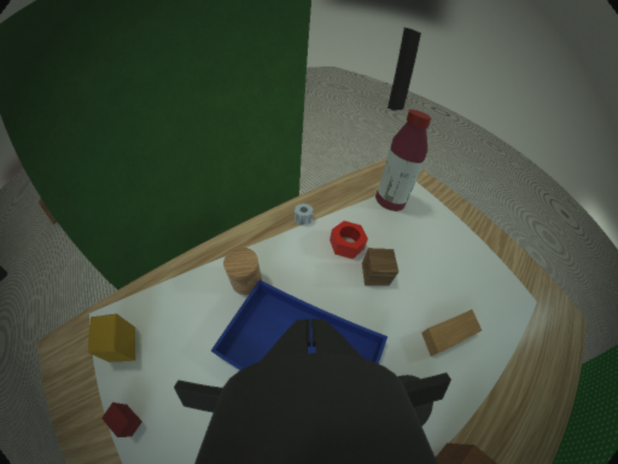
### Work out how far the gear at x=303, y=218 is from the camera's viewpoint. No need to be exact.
29 centimeters

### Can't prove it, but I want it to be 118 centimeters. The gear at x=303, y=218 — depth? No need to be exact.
29 centimeters

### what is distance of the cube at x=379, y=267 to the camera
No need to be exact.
23 centimeters

